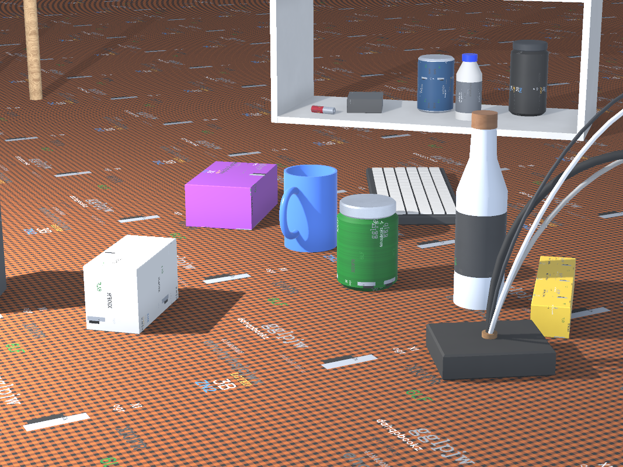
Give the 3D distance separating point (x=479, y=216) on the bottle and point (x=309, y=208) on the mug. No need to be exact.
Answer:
approx. 31 centimetres
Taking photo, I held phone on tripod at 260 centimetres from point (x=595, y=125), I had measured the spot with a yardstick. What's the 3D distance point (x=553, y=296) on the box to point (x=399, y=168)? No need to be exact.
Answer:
approx. 73 centimetres
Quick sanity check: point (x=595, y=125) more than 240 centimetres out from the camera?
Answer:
yes
